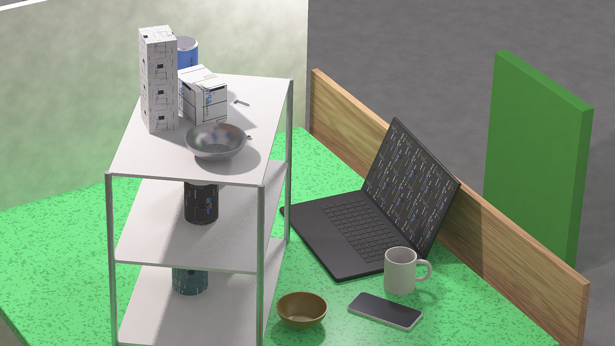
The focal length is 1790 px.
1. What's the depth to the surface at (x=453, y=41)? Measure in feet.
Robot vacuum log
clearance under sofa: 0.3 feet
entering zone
23.6 feet.
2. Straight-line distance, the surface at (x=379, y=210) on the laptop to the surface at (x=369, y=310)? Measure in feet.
1.4 feet.
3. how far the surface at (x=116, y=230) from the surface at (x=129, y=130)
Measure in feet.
1.7 feet.
